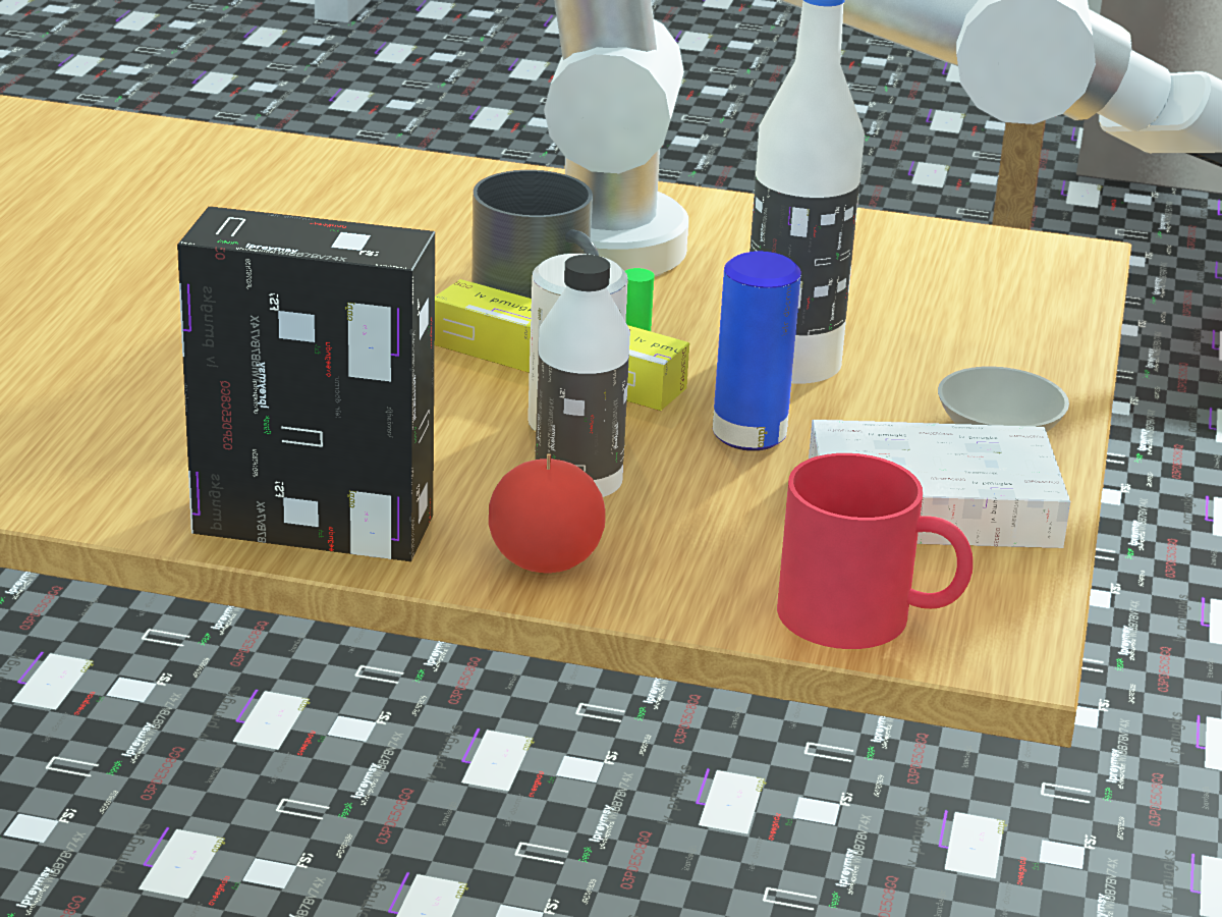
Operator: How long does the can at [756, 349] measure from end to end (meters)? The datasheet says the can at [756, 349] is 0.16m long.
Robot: 0.16
